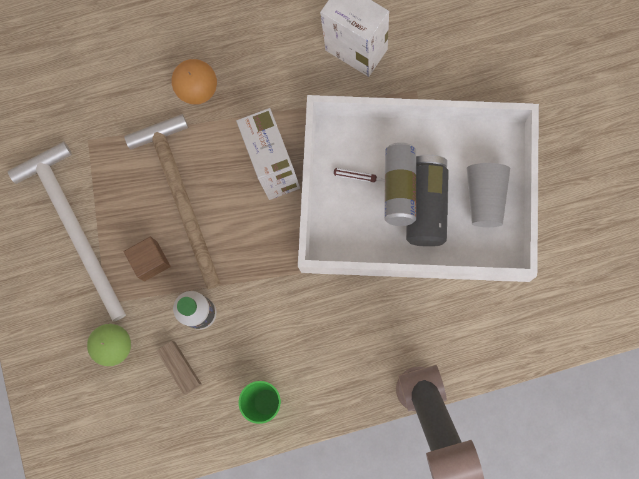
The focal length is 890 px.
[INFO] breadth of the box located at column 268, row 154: 0.06 m
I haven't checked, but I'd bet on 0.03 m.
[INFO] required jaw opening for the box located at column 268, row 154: 0.06 m
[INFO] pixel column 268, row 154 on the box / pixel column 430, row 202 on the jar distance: 0.29 m
